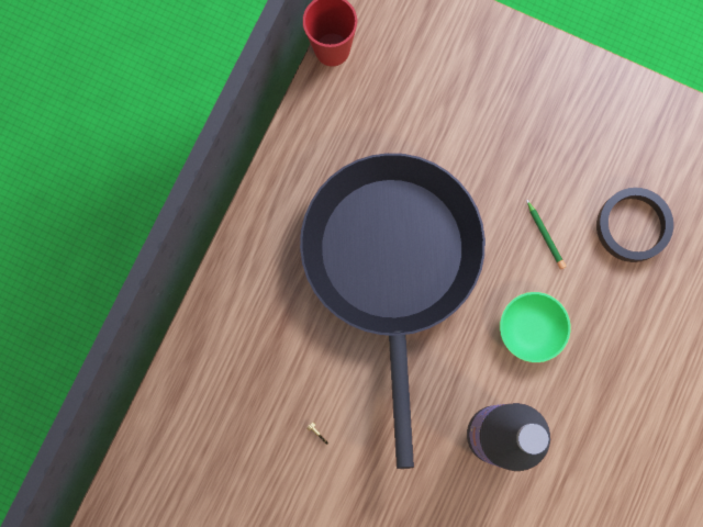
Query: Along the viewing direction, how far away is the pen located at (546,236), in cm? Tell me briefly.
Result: Maybe 138.2 centimeters.
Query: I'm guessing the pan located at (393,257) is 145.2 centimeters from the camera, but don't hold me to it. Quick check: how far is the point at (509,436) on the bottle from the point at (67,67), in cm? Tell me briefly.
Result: Looks like 149.9 centimeters.
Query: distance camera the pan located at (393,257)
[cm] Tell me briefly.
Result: The depth is 138.5 centimeters.
